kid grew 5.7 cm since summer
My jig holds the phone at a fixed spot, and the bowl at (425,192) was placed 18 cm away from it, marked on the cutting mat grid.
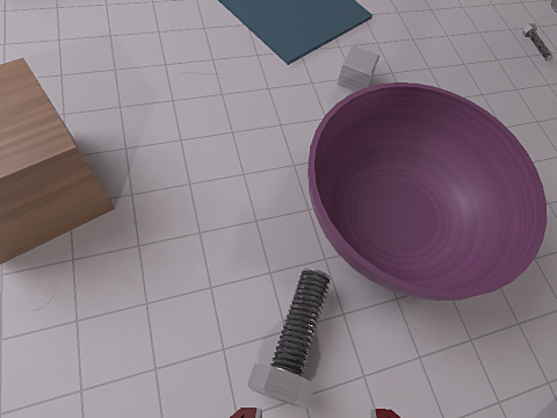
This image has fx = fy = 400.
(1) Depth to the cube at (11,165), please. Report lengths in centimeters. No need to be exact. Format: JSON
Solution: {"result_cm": 13}
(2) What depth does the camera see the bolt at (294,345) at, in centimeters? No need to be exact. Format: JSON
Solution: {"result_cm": 14}
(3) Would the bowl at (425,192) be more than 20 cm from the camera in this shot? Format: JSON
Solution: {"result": false}
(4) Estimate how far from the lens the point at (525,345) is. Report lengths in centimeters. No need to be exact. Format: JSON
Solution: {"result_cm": 15}
